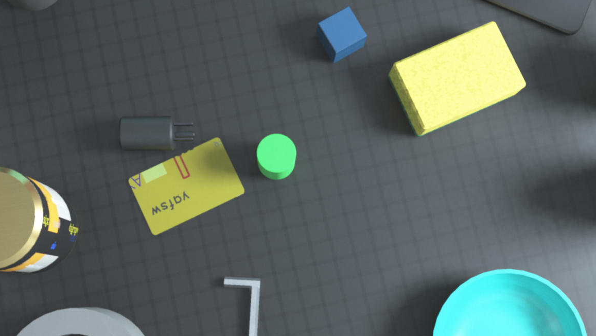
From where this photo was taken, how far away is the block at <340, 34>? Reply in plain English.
It's 26.2 in away.
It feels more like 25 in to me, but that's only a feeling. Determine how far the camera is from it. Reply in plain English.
The camera is 26.2 in from the block at <340, 34>.
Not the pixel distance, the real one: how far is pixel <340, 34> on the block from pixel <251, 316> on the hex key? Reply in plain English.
They're about 9.7 in apart.
